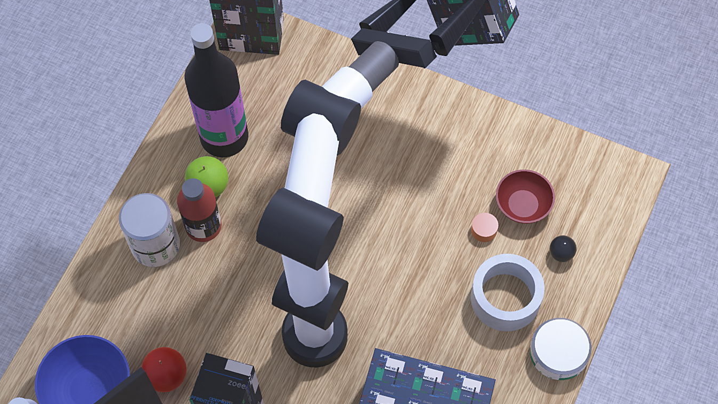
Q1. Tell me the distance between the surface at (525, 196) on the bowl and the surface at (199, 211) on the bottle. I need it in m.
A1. 0.5 m

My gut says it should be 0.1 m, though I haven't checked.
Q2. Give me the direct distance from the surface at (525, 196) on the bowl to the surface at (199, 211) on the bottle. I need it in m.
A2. 0.5 m

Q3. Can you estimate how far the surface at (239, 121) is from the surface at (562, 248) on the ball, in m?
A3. 0.51 m

